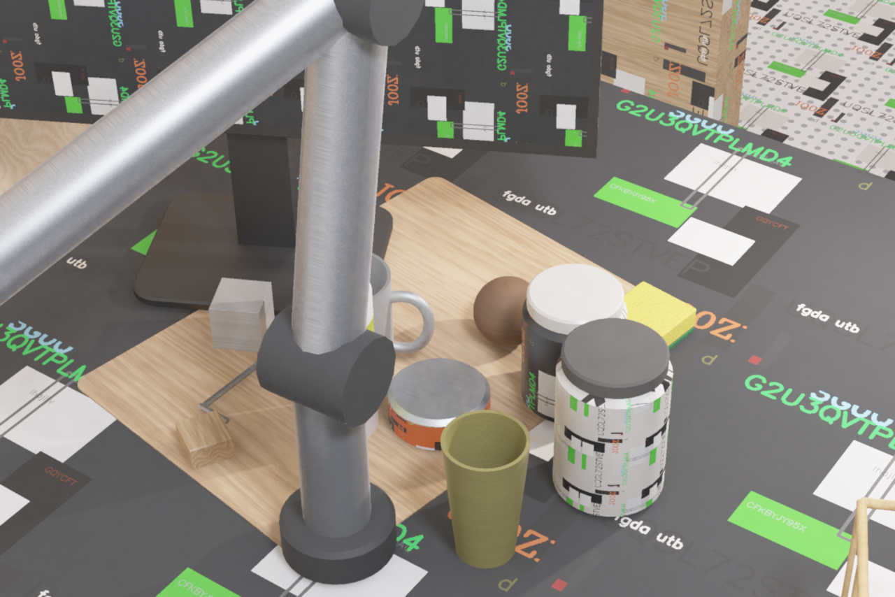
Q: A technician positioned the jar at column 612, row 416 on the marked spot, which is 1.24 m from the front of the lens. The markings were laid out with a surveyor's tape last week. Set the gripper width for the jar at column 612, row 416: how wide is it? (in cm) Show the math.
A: Depth ≈ 124.0 cm (given)
Edge pixels: (555, 414), (668, 419)
Size in the image = √((668 - 555)² + (419 - 414)²) = 113 px
Focal length ≈ 1810 px
Real size = depth · size in the image / focal length = 124.0 · 113 / 1810 = 7.7 cm
